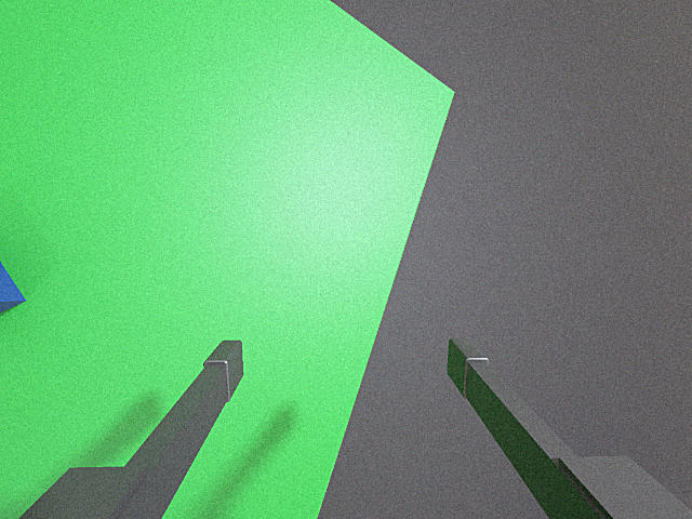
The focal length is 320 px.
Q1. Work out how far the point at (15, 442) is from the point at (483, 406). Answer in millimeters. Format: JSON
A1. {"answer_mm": 260}

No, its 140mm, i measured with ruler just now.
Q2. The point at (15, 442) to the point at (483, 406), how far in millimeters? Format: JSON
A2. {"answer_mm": 140}

